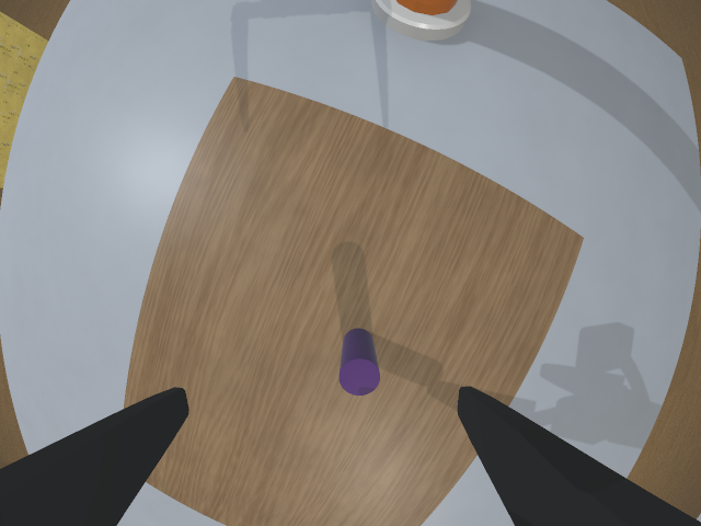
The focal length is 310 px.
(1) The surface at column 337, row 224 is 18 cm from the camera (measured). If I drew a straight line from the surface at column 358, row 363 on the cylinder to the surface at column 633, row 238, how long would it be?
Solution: 23.4 cm
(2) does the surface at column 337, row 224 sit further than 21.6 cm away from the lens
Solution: no
